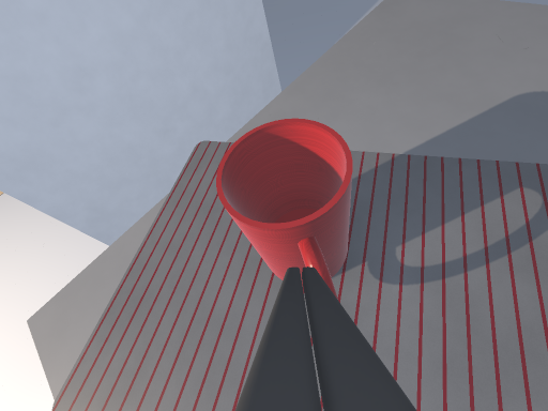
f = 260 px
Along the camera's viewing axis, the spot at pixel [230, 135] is 76.7 centimetres out.
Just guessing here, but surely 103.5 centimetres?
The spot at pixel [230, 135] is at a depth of 76.7 centimetres.
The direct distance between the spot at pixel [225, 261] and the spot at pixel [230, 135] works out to 59.8 centimetres.
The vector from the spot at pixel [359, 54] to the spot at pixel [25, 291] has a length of 158.4 centimetres.
